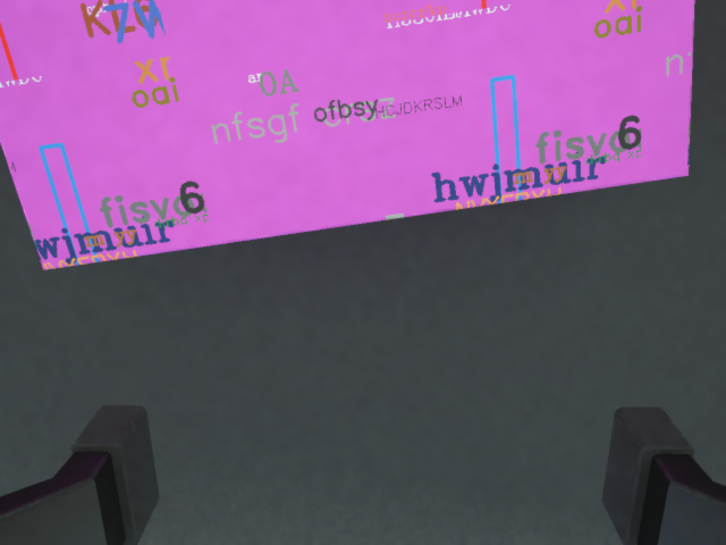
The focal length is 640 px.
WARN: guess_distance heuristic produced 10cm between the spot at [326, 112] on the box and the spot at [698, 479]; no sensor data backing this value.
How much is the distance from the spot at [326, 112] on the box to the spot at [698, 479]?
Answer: Roughly 10.2cm
